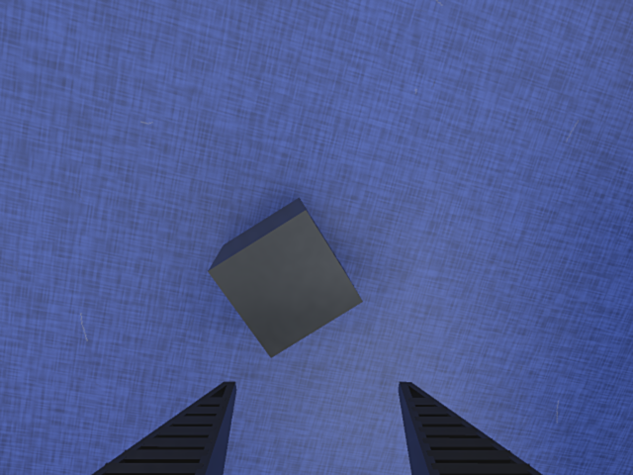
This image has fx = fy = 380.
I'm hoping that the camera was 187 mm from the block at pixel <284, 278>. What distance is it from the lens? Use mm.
142 mm.
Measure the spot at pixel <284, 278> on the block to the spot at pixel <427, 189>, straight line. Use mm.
86 mm.
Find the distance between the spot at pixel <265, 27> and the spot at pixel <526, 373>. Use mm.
218 mm.
